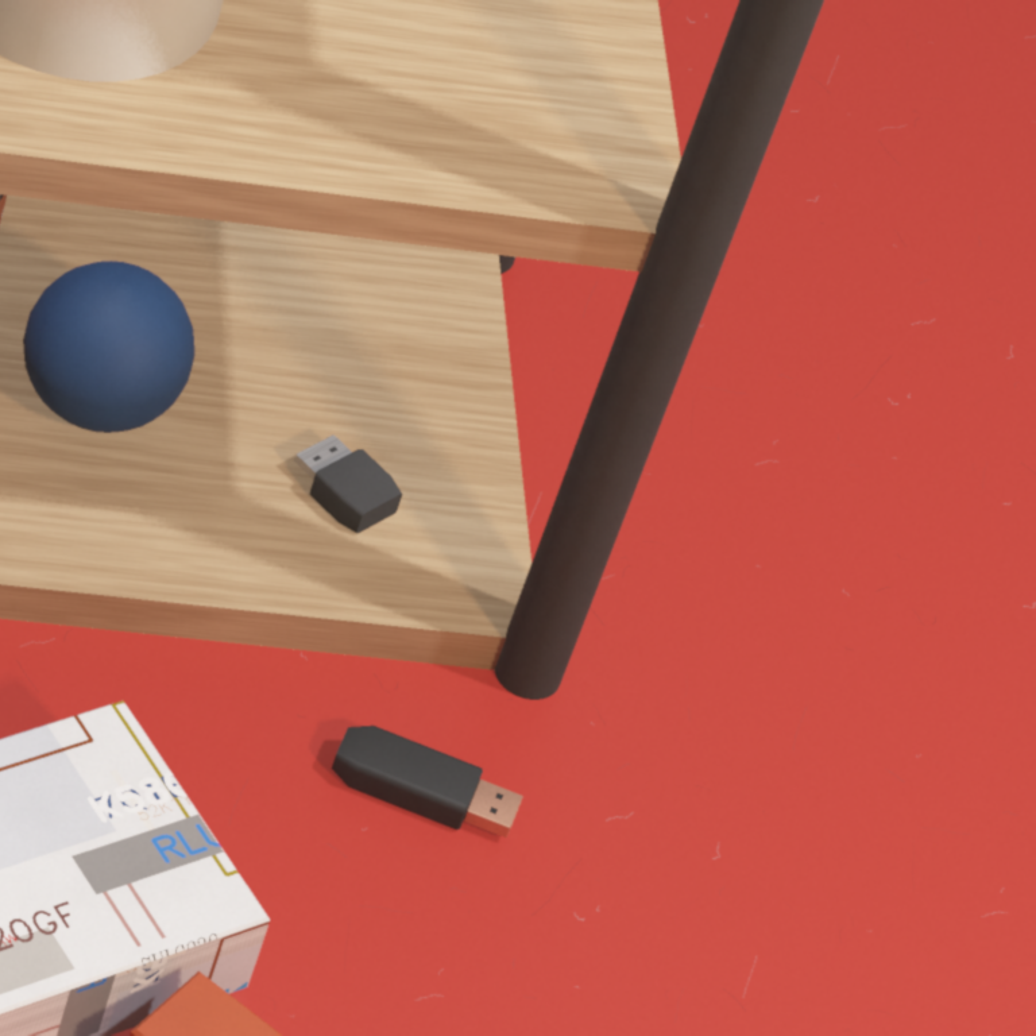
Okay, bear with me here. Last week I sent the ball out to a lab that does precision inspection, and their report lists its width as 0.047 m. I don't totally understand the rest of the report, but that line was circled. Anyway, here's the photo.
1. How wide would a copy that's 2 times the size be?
0.094 m
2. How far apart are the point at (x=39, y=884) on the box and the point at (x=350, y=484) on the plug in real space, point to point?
0.183 m
